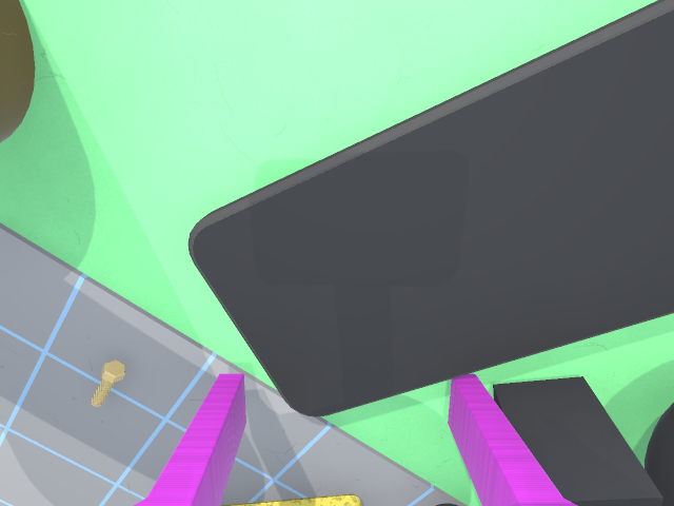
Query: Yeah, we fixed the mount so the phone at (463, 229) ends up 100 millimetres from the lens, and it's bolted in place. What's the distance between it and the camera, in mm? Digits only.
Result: 100
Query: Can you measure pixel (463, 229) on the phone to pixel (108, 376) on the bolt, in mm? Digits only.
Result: 116
